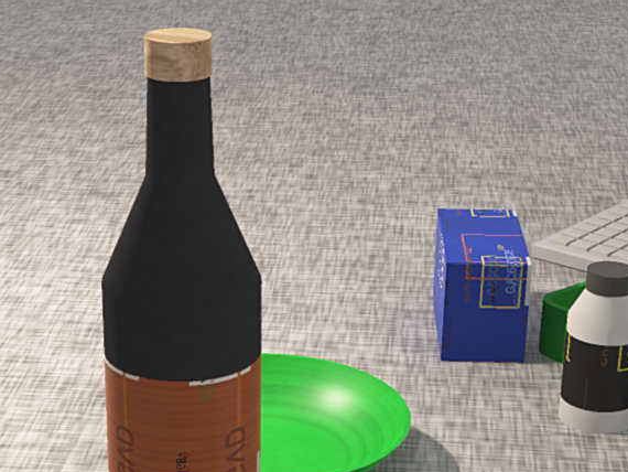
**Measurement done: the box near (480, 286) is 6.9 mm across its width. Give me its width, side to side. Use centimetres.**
I think there's been a mix-up: it looks like 6.9 cm, not 6.9 mm.

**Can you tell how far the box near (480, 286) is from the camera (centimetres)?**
Roughly 111.5 cm from the viewpoint.

